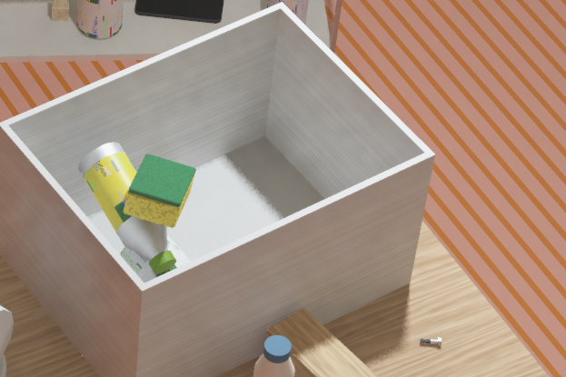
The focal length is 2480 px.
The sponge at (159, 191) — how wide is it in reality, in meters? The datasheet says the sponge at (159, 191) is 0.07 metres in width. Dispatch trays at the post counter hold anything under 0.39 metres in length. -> 0.07
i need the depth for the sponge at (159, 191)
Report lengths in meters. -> 3.03
